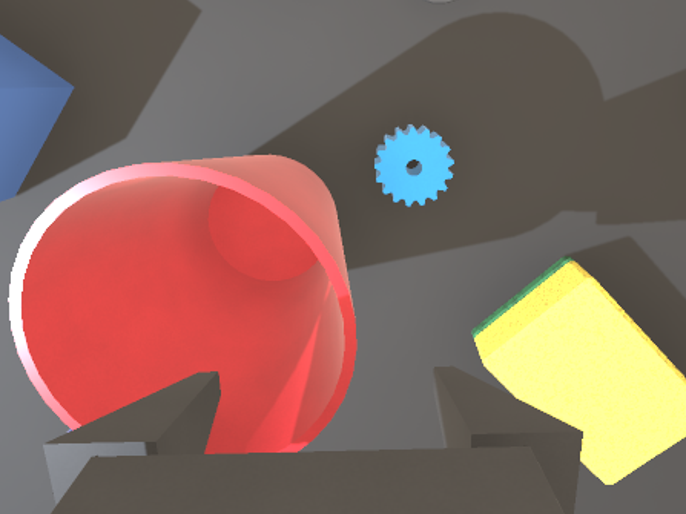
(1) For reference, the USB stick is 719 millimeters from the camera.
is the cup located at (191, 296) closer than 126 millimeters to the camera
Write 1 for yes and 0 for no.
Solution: 0
